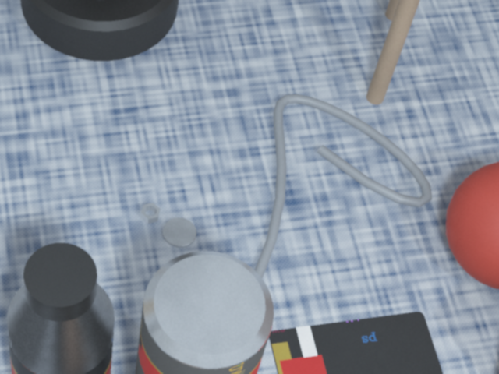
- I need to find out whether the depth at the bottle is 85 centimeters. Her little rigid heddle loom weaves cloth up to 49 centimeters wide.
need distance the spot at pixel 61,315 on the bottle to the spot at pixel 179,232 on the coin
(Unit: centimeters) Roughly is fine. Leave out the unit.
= 17
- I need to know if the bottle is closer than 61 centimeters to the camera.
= Yes
